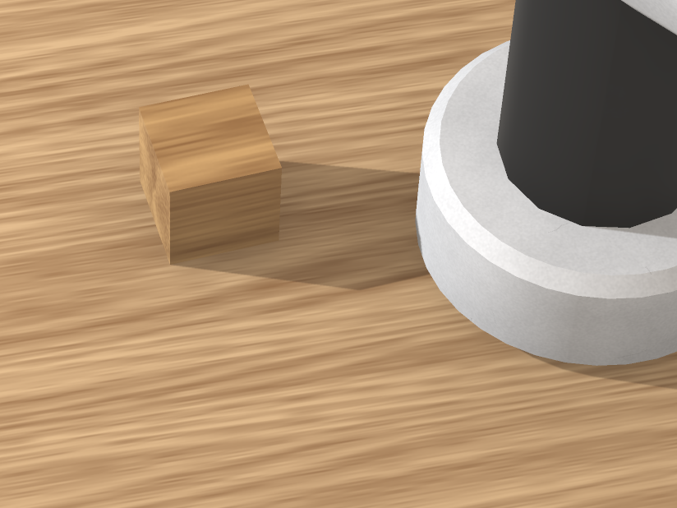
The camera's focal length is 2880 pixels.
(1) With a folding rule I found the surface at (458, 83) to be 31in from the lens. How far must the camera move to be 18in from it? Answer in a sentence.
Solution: That comes to 13in.
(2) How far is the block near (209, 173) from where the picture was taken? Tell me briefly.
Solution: Depth: 30.4in.
